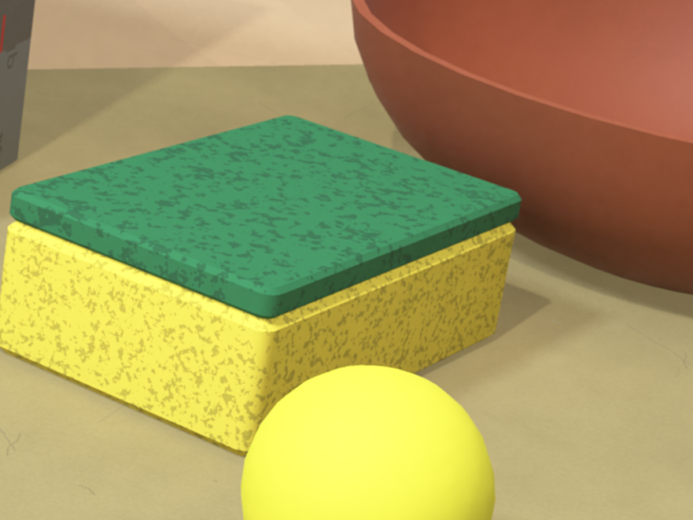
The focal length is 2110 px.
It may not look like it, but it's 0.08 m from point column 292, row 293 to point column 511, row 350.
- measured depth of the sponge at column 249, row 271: 0.33 m.
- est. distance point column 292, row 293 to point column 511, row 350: 0.08 m.
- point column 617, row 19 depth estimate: 0.53 m.
